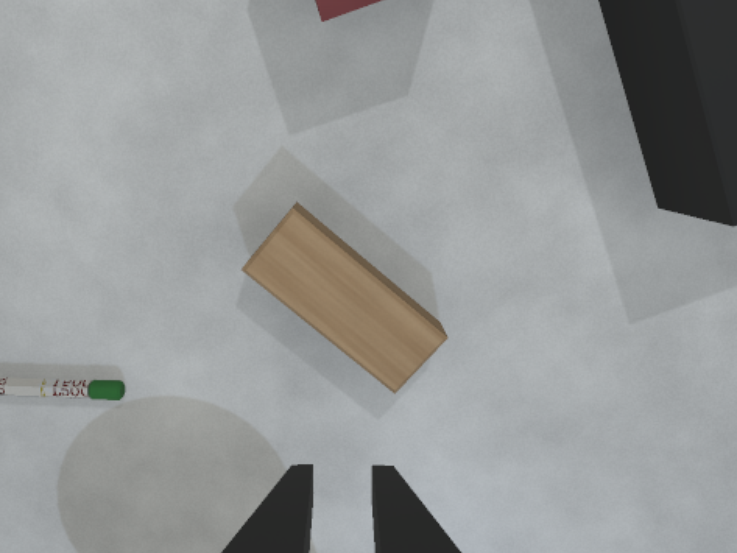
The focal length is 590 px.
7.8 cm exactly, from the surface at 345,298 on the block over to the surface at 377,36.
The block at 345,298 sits 17.6 cm from the camera.
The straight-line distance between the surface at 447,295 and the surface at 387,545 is 12.8 cm.
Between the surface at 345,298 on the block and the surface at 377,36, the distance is 7.8 cm.
